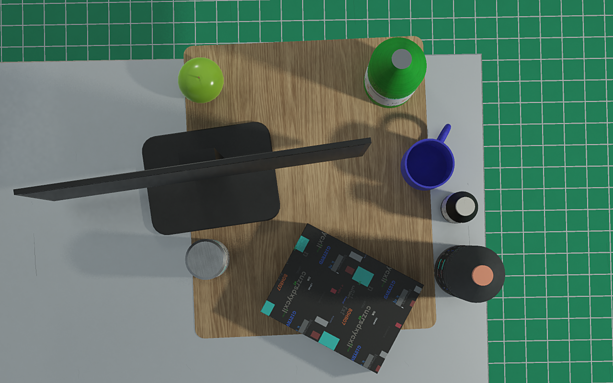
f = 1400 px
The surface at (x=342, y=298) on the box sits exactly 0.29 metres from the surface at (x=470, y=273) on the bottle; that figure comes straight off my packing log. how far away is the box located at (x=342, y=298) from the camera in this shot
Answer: 2.28 metres
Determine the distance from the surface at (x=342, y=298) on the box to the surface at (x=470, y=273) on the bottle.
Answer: 0.29 metres
